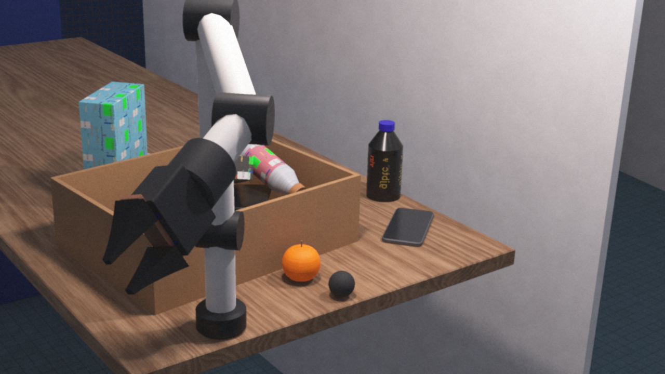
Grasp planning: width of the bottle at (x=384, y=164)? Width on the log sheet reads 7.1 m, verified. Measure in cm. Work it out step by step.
7.1 m can't be right, so I'll go by the picture.
Depth ≈ 175.0 cm
Opposite edges: (368, 160), (402, 162)
Apparent span = √((402 − 368)² + (162 − 160)²) = 34 px
Focal length ≈ 950 px
Actual span = depth × apparent span ÷ focal length = 175.0 × 34 ÷ 950 = 6.3 cm
